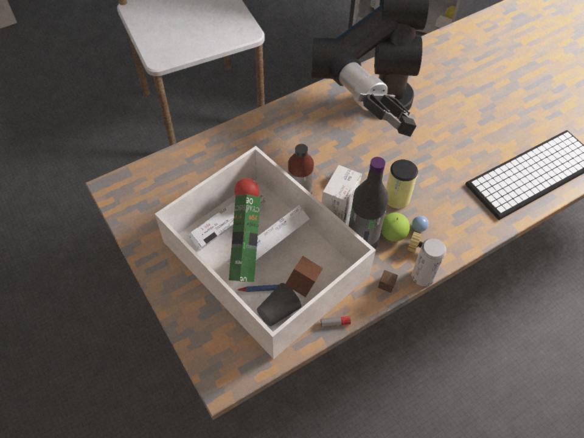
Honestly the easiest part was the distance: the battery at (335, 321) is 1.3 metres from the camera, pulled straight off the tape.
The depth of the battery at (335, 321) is 1.3 metres.
